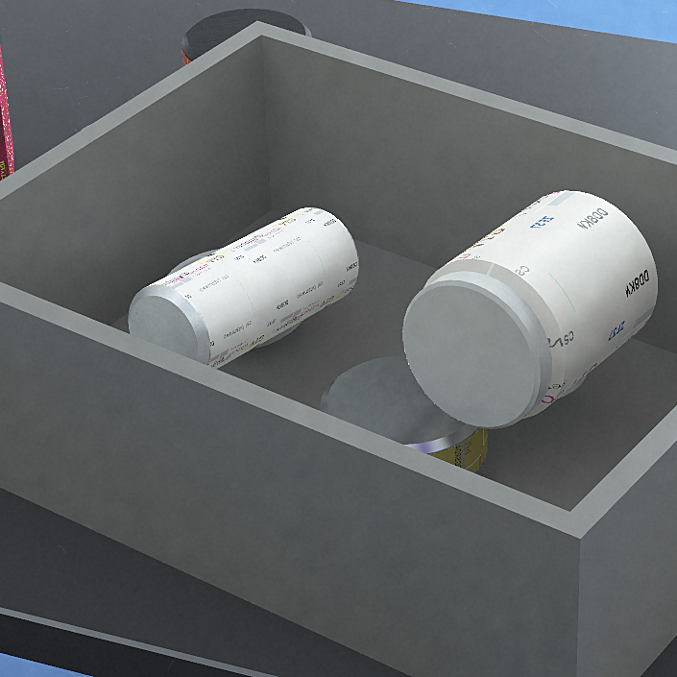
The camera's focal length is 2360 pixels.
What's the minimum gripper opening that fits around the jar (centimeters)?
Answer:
That'd be about 8.3 cm.
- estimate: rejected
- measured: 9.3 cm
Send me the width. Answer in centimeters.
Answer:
9.3 cm
